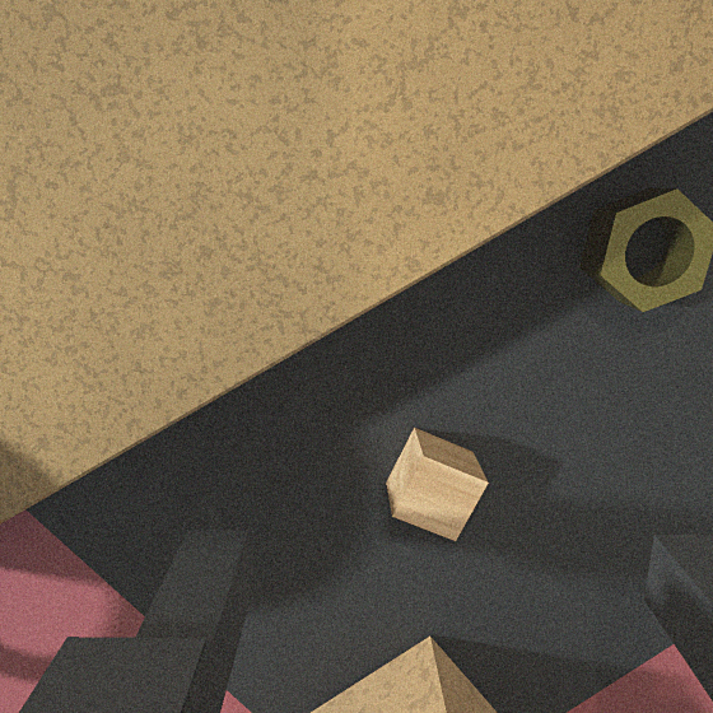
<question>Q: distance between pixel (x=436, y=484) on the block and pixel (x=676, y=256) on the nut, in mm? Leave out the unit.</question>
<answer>83</answer>
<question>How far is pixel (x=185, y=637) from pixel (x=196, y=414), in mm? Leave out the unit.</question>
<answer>72</answer>
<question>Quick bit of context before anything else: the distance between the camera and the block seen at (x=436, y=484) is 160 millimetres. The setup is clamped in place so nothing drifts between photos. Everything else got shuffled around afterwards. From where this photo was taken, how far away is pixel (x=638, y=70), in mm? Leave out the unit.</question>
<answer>108</answer>
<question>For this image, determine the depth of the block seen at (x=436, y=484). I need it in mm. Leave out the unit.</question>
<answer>160</answer>
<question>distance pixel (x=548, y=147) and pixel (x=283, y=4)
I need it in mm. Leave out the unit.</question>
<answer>52</answer>
